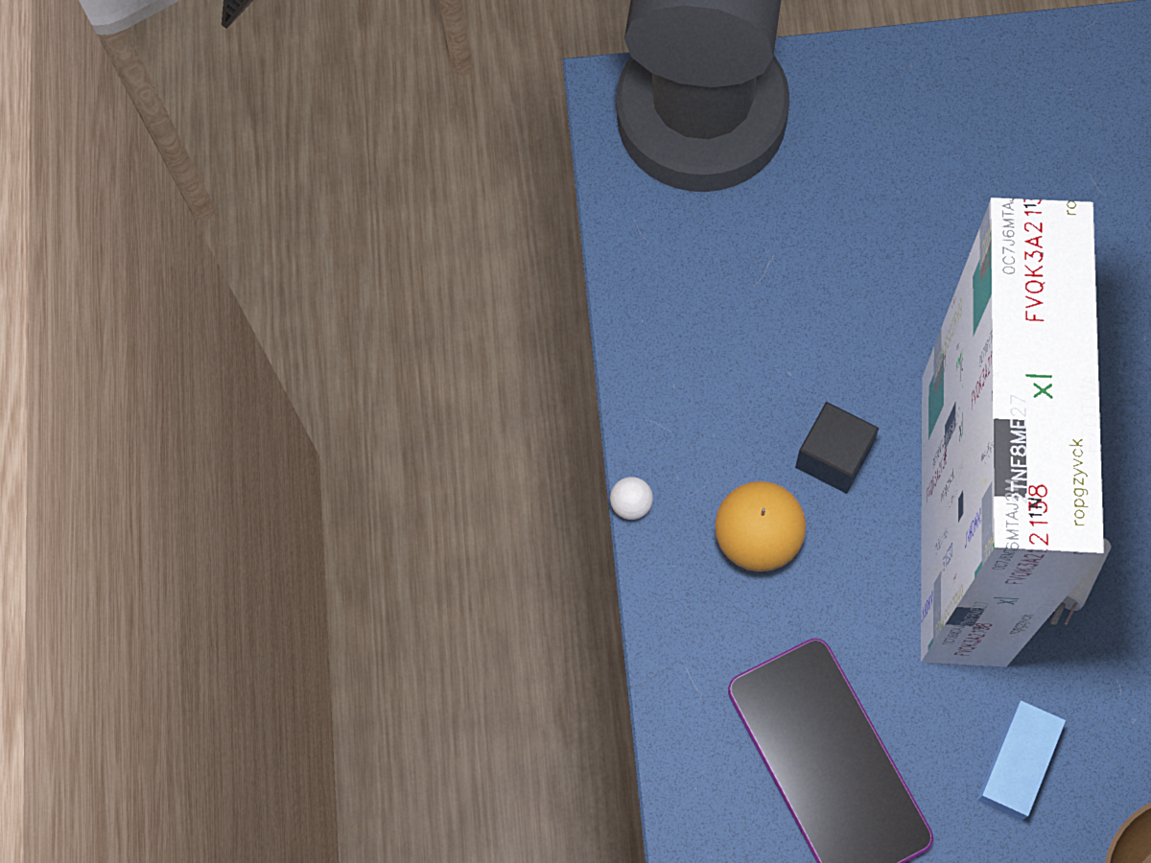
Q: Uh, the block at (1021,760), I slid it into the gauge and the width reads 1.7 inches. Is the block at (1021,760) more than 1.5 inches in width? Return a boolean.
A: True
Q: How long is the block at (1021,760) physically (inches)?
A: 3.6 inches end to end.
